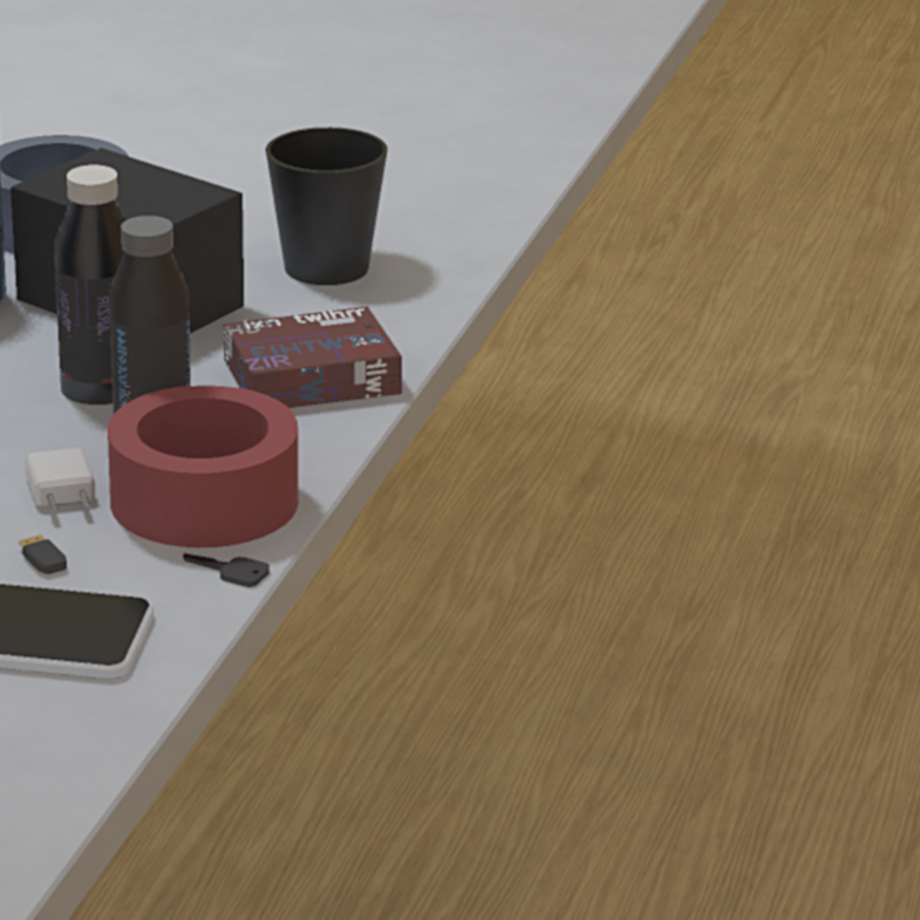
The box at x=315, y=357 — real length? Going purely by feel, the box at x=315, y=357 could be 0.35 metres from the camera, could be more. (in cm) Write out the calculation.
Distance from the camera ≈ 183.9 cm
Edges: (228, 369), (397, 348)
Size in the image = √((397 − 228)² + (369 − 348)²) = 170 px
Focal length ≈ 2970 px
Real size = distance from the camera × size in the image ÷ focal length = 183.9 × 170 ÷ 2970 = 10.5 cm
